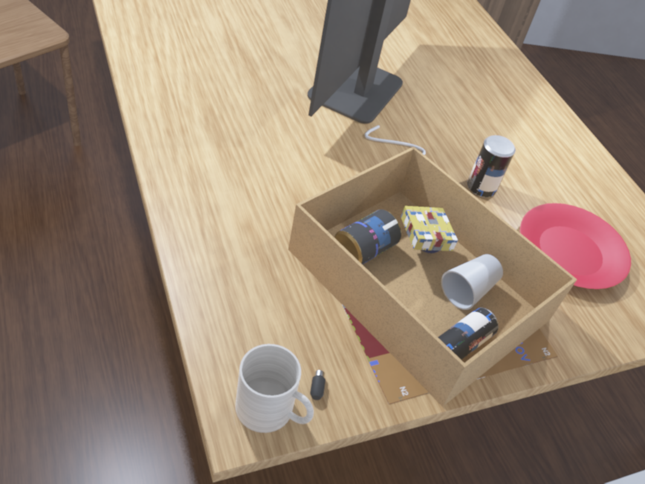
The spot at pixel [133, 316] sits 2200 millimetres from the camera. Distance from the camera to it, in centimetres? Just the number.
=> 220
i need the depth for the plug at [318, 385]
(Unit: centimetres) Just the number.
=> 110.5
